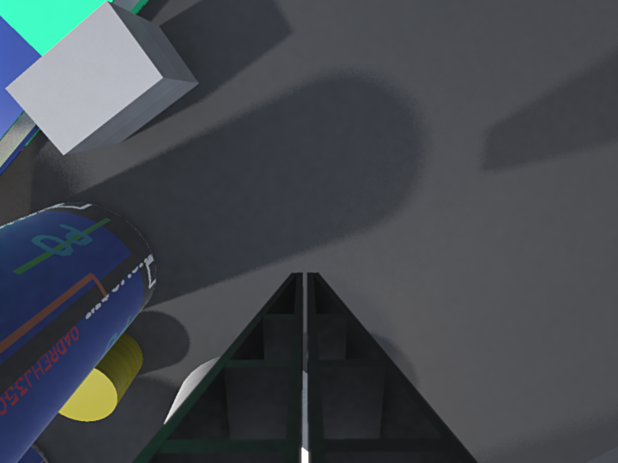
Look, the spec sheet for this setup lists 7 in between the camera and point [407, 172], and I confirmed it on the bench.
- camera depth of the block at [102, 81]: 5 in.
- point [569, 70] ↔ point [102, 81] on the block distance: 8 in.
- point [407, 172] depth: 7 in.
